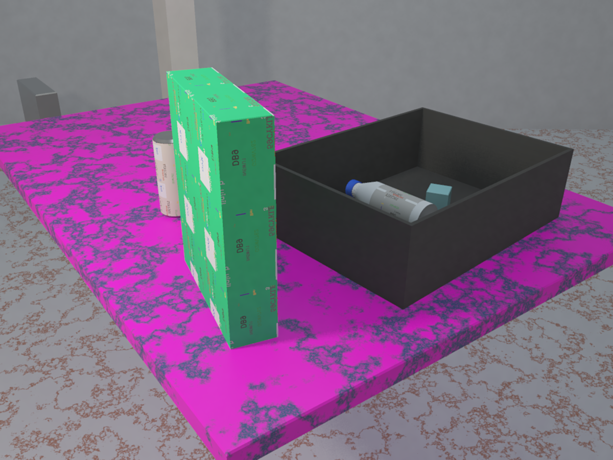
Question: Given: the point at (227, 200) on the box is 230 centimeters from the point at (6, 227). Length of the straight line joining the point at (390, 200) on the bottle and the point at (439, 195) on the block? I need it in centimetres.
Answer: 10.2 centimeters

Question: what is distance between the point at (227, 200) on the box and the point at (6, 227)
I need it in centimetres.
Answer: 230 centimeters

